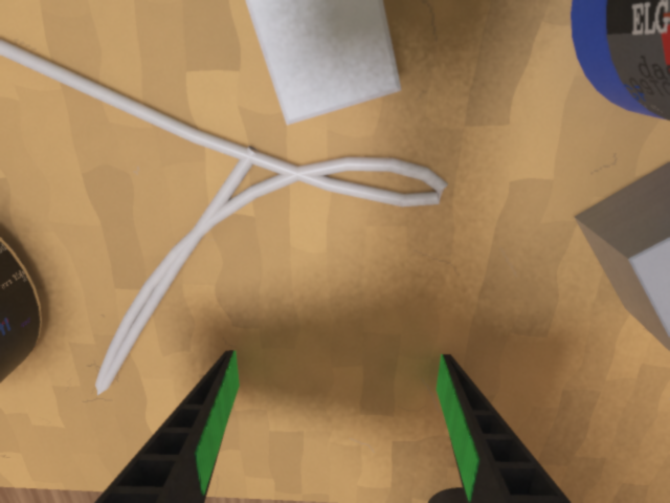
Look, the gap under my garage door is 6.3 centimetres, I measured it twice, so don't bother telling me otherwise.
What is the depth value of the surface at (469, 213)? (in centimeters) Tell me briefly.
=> It's 11.6 centimetres away.
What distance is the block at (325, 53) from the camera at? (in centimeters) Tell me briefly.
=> I'd estimate 7.8 centimetres.
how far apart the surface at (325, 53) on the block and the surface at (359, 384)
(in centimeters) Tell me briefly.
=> That's roughly 10.9 centimetres.
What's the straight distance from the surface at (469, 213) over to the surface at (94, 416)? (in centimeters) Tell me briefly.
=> About 15.7 centimetres, straight-line.
